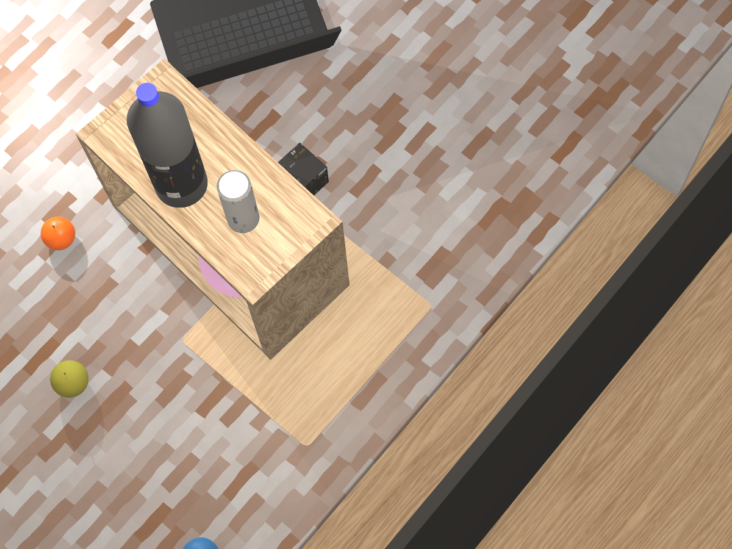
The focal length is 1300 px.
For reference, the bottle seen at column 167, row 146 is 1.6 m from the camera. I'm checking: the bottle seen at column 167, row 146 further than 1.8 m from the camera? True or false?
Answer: False
